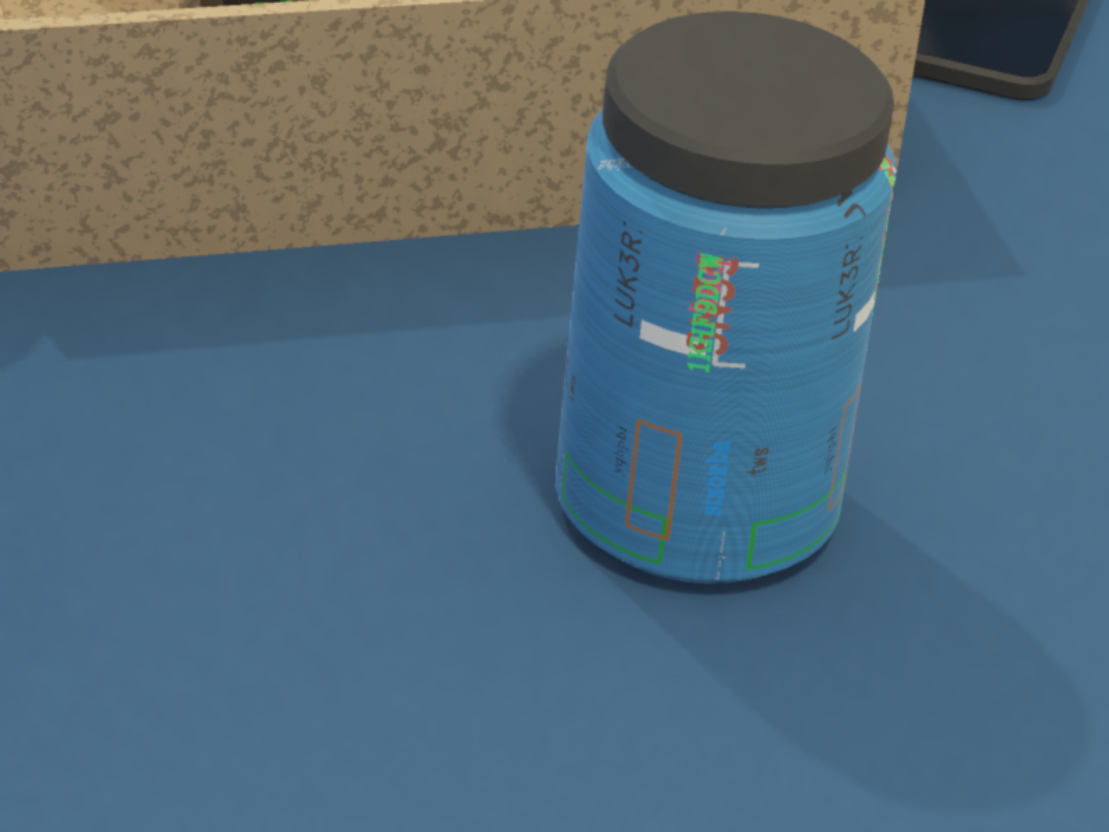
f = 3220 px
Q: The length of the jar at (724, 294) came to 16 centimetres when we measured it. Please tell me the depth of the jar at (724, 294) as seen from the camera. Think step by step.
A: True span = 16.0 cm (given)
Edges: (673, 578), (764, 14)
Span in pixels = √((764 - 673)² + (578 - 14)²) = 571 px
Distance from the camera = focal length × true span / span in pixels = 3220 × 16.0 / 571 = 90.2 cm
